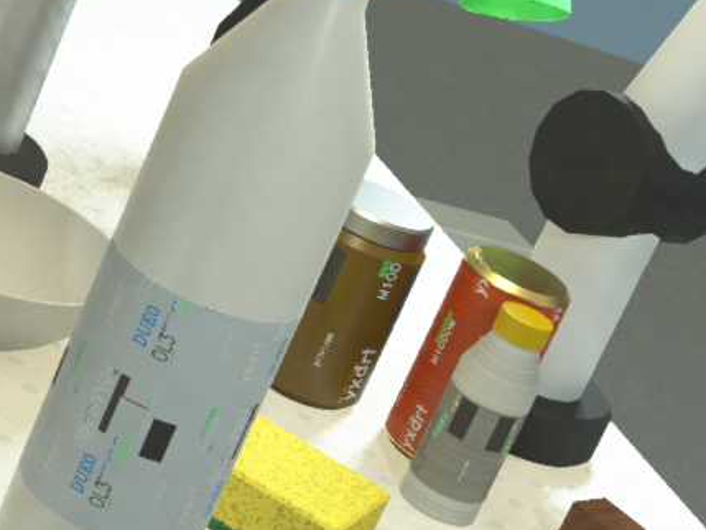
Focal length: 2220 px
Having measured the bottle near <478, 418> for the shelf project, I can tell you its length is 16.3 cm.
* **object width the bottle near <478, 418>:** 5.9 cm
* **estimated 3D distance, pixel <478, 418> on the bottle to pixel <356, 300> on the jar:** 14.2 cm
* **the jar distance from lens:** 162.4 cm
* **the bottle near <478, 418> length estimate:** 16.3 cm
